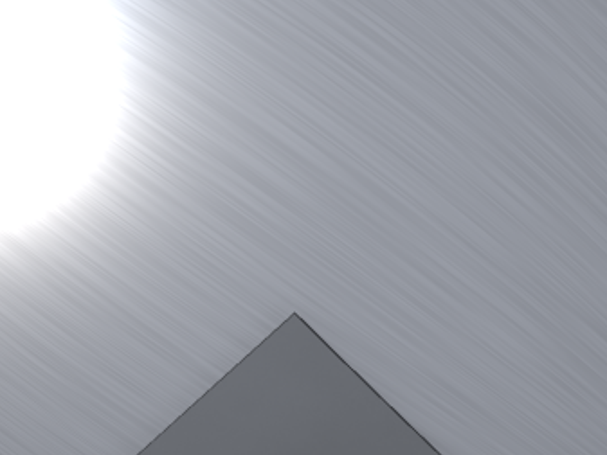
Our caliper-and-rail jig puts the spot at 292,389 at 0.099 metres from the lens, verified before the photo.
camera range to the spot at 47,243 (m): 0.097
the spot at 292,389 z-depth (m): 0.099
